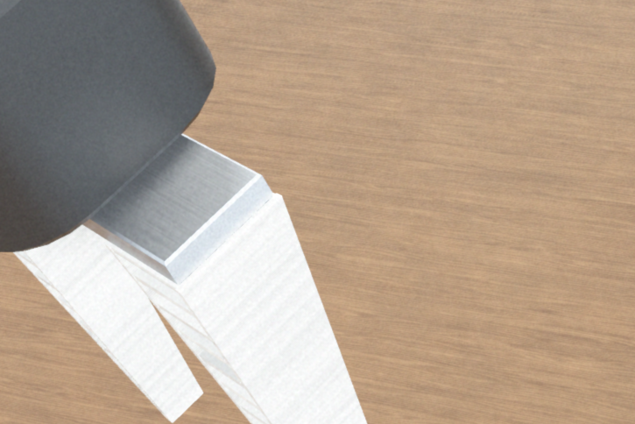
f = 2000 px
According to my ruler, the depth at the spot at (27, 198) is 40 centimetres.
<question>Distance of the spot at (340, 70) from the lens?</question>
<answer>Approx. 314.9 centimetres</answer>
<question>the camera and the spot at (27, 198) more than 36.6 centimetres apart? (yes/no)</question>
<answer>Yes</answer>
